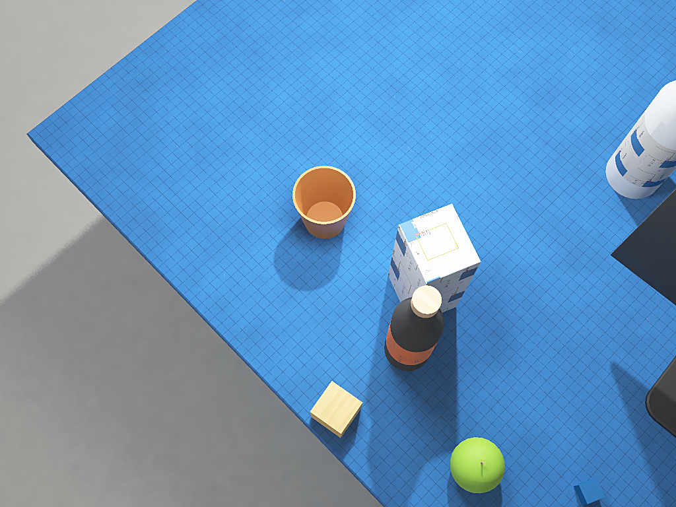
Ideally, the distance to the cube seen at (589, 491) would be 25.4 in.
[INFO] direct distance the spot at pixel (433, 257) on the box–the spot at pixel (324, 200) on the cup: 10.3 in
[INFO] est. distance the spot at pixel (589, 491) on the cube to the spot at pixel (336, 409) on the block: 12.5 in
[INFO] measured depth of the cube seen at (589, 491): 38.1 in
